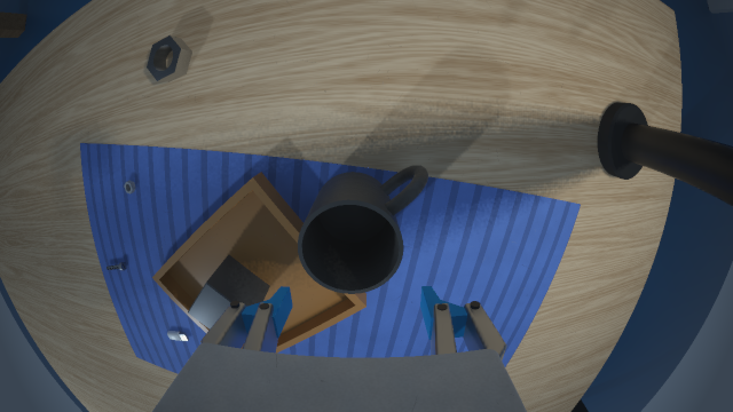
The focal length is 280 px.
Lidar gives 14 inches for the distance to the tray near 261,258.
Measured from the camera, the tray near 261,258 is 14 inches away.
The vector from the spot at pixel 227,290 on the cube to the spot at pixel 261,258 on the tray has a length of 2.7 inches.
